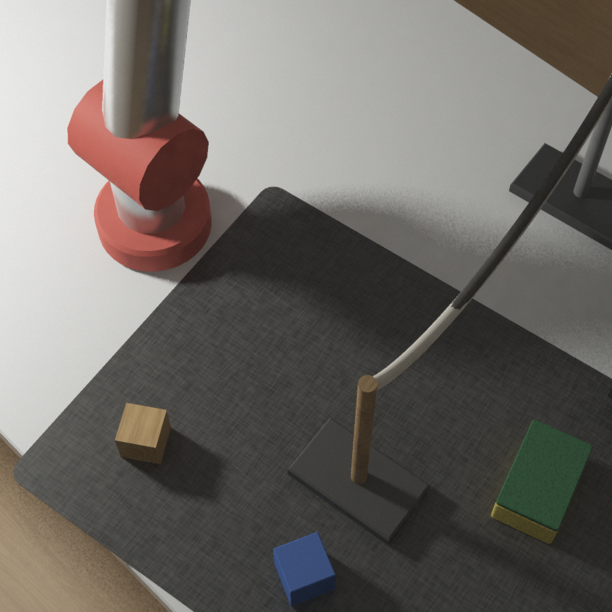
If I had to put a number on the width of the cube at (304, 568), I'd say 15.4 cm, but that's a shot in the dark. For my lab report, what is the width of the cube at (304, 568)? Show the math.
Distance ≈ 94.0 cm
Edge pixels: (280, 578), (328, 559)
Apparent size = √((328 - 280)² + (578 - 559)²) = 52 px
Focal length ≈ 1140 px
Real size = distance · apparent size / focal length = 94.0 · 52 / 1140 = 4.3 cm
